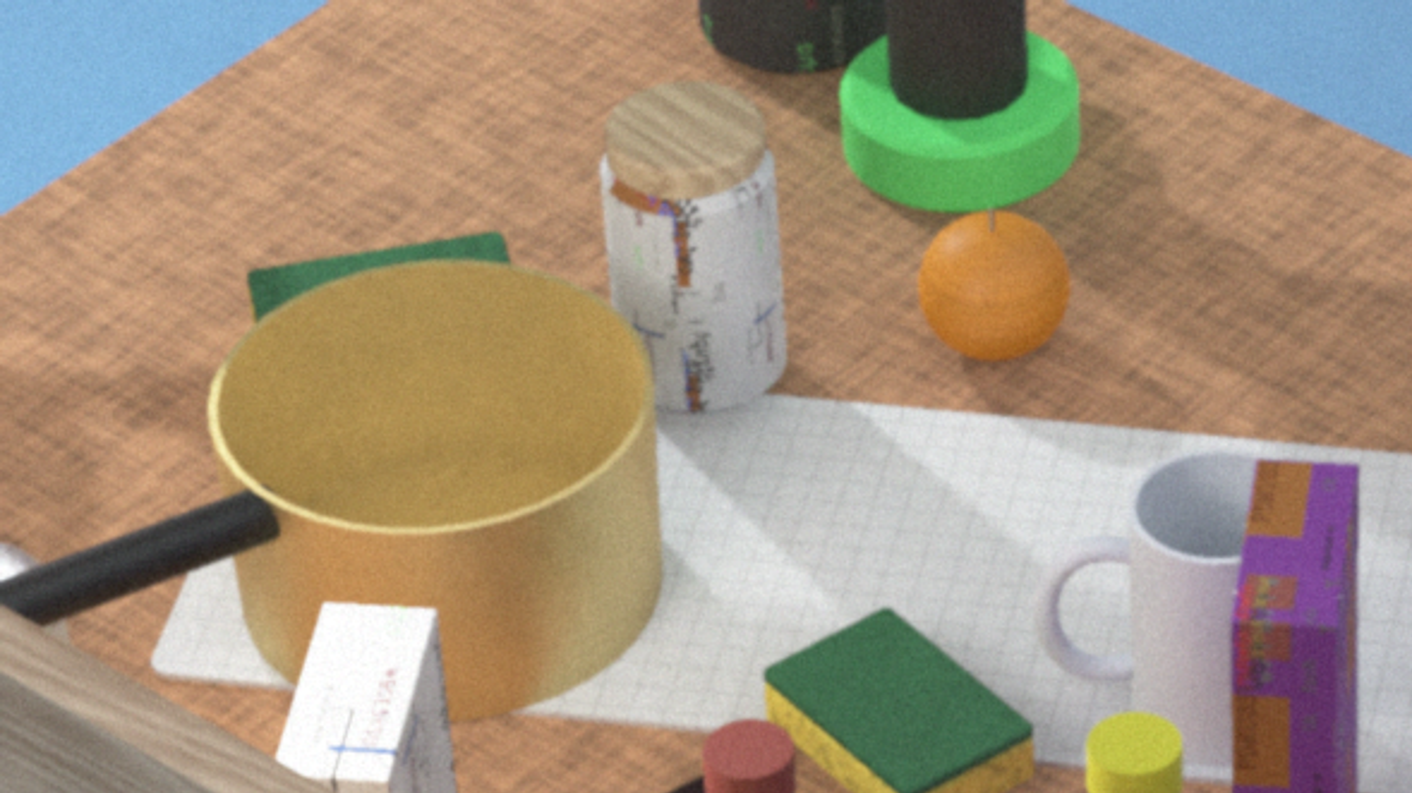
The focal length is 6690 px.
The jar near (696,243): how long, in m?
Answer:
0.13
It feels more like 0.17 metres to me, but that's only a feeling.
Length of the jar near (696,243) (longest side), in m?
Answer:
0.13
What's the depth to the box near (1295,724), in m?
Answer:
2.35
